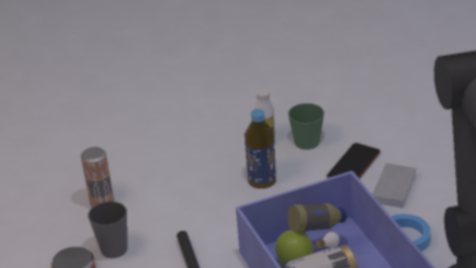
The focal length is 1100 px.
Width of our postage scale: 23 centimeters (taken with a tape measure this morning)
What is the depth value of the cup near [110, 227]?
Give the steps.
Physical size ≈ 6.6 cm
Endpoints: (92, 229), (126, 229)
Size in the image = 126 - 92 = 34 px
Distance = focal length × physical size / size in the image = 1100 × 6.6 / 34 = 213.5 cm
